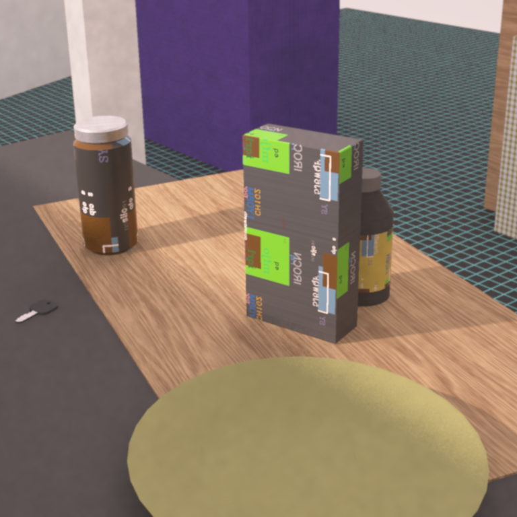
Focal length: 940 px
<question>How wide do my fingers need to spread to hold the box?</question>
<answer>10.2 centimetres</answer>
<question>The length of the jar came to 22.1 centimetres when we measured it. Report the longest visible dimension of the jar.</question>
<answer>That's given as 22.1 centimetres.</answer>
